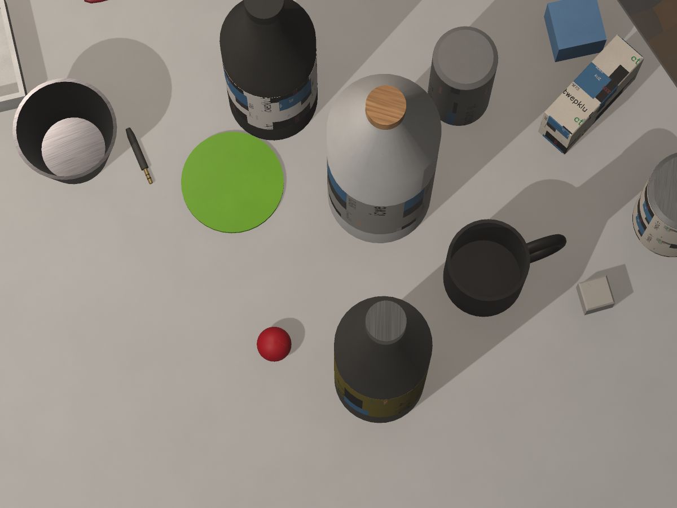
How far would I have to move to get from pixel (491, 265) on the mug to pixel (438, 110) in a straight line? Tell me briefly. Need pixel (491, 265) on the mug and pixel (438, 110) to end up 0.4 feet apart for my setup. Around 0.5 feet.
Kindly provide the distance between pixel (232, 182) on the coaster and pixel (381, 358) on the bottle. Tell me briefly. Somewhere around 1 foot.
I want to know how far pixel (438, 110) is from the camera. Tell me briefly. Approximately 7.4 feet.
